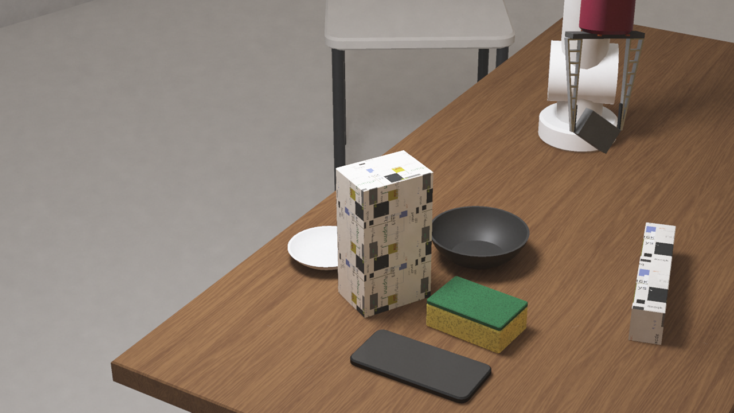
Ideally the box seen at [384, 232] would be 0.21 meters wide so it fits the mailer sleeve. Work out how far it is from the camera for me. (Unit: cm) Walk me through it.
Real span ~ 11.2 cm
Opposite edges: (337, 235), (431, 233)
Span in the image = sqrt((431 - 337)**2 + (235 - 233)**2) = 94 px
Focal length ~ 1230 px
Depth = focal length * real span / span in the image = 1230 * 11.2 / 94 = 146.6 cm
